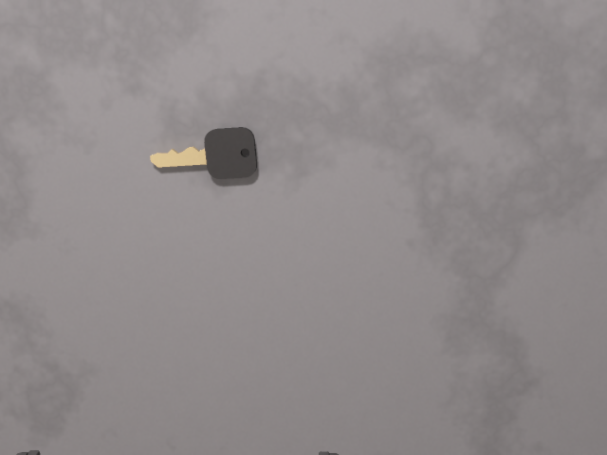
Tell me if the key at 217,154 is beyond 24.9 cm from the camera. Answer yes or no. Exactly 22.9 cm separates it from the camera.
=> no
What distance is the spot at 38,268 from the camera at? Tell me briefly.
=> 24.9 cm.
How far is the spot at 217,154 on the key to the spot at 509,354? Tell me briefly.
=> I get 13.8 cm.
